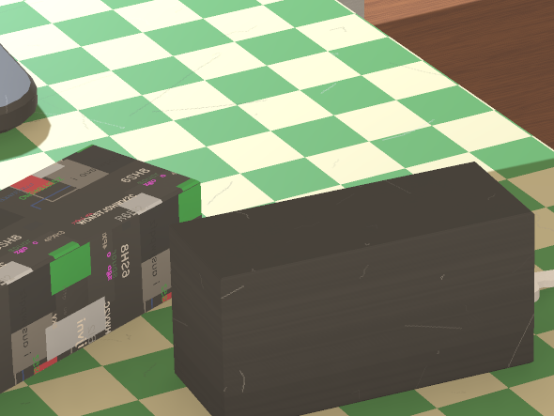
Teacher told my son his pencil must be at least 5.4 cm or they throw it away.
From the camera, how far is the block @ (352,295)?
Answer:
About 114.4 cm.
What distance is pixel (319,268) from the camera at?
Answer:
About 113.6 cm.
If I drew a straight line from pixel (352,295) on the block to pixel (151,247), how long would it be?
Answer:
About 9.1 cm.
